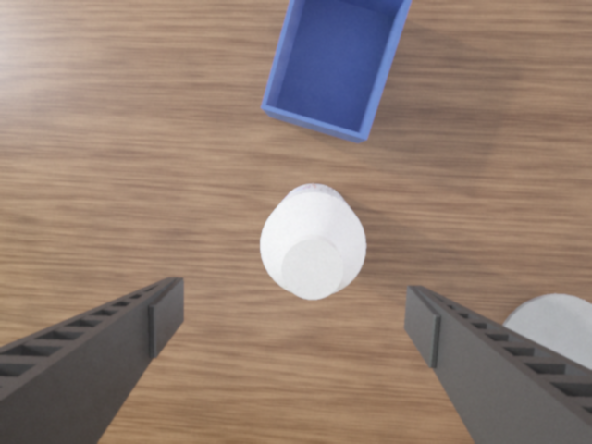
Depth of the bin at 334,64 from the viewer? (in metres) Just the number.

0.318

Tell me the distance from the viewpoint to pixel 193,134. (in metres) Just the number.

0.336

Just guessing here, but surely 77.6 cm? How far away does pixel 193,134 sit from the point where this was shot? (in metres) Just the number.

0.336

